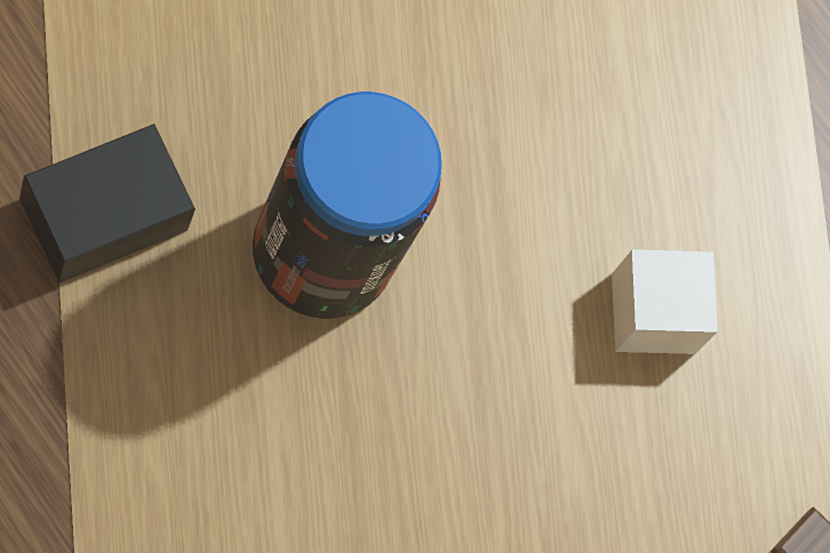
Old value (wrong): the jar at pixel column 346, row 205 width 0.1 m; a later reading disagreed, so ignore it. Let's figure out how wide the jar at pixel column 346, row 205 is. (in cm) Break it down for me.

Distance from the camera ≈ 141.5 cm
Endpoints: (279, 171), (414, 239)
Apparent size = sqrt((414 - 279)^2 + (239 - 171)^2) = 151 px
Focal length ≈ 3060 px
Real size = distance from the camera * apparent size / focal length = 141.5 * 151 / 3060 = 7.0 cm
